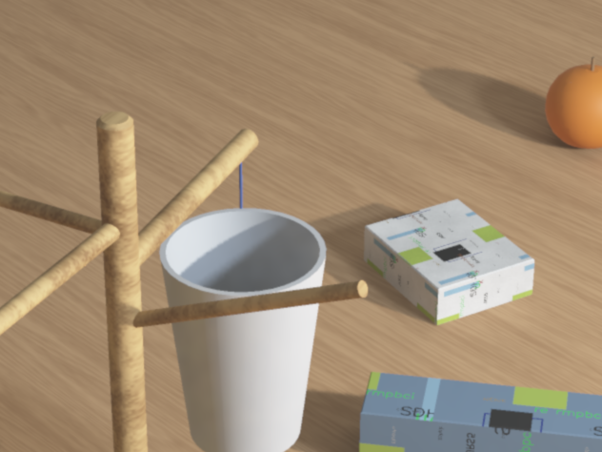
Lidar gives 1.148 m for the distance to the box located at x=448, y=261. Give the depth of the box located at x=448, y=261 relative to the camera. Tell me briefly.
That's 1.148 m.
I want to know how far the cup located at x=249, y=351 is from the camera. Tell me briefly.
The camera is 0.875 m from the cup located at x=249, y=351.
